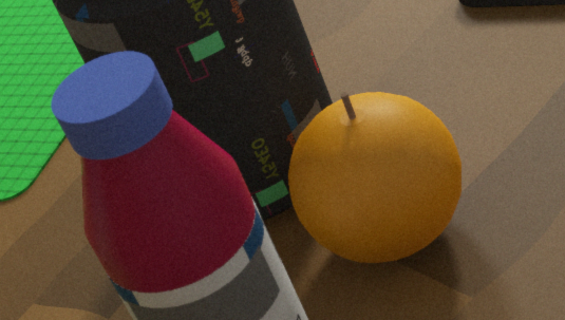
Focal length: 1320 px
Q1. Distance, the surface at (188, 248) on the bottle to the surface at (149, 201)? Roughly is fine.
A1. 0.02 metres

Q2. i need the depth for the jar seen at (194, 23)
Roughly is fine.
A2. 0.45 metres

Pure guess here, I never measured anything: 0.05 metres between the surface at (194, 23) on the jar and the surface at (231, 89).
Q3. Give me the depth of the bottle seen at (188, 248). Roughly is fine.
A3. 0.36 metres

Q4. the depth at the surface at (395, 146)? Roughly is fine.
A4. 0.44 metres

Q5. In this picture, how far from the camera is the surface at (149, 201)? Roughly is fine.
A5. 0.36 metres

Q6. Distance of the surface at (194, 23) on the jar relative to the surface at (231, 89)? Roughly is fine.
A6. 0.03 metres

